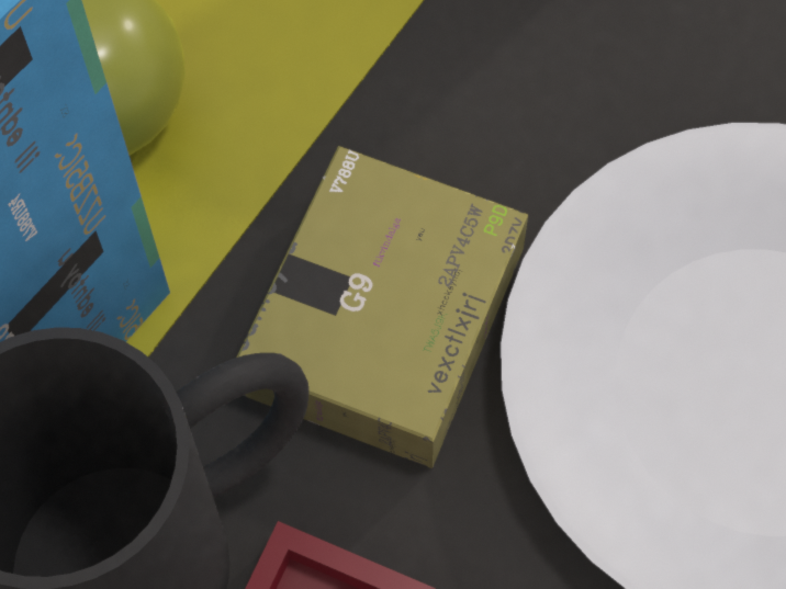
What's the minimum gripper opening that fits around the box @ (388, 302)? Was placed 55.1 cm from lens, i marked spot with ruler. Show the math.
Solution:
Depth = 55.1 cm, as given
Opposite edges: (283, 262), (482, 344)
Apparent size = sqrt((482 - 283)^2 + (344 - 262)^2) = 215 px
Focal length ≈ 1770 px
Real size = depth * apparent size / focal length = 55.1 * 215 / 1770 = 6.7 cm
